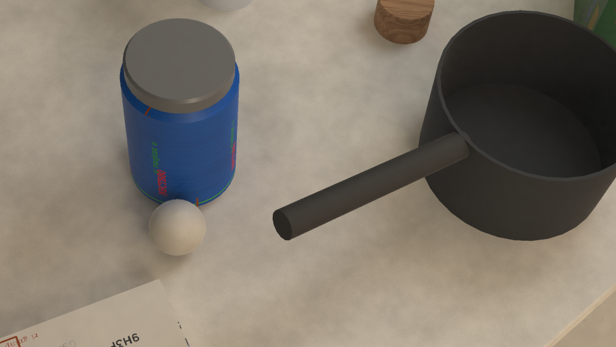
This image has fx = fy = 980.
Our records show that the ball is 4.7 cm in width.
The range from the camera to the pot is 98.7 cm.
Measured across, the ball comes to 4.7 cm.
